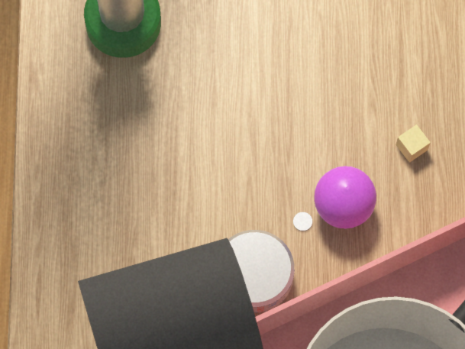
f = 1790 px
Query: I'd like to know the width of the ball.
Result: Close to 0.06 metres.
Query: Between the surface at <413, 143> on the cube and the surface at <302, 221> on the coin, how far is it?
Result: About 0.15 metres.
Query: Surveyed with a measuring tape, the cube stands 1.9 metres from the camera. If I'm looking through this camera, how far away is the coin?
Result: Depth: 1.9 metres.
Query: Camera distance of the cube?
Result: The answer is 1.9 metres.
